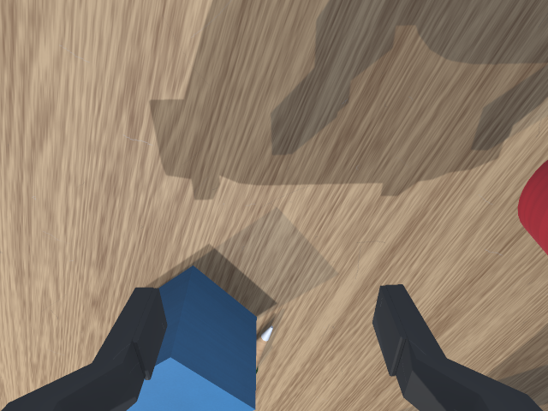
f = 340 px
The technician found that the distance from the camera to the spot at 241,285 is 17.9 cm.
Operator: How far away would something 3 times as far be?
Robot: That would be 53.7 cm.
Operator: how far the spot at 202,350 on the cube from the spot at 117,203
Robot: Straight line: 7.4 cm.
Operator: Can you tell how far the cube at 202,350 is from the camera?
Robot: The depth is 14.3 cm.
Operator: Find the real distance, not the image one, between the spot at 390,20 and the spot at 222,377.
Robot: It comes to 15.2 cm.
